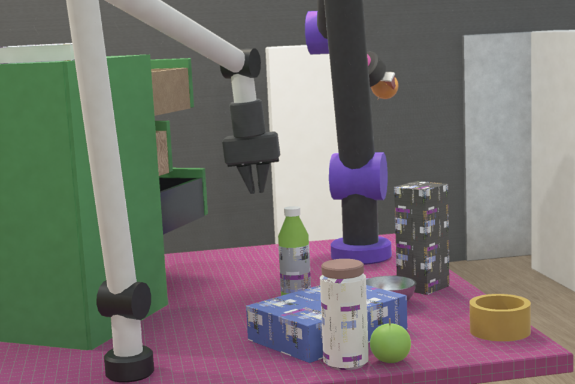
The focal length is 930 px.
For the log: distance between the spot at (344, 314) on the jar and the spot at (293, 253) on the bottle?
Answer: Looks like 0.37 m.
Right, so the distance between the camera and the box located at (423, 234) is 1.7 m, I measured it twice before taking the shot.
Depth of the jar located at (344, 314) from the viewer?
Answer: The depth is 1.34 m.
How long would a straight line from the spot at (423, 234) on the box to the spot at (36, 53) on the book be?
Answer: 0.75 m
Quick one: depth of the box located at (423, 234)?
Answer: That's 1.7 m.
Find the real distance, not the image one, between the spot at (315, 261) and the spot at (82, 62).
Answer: 0.88 m
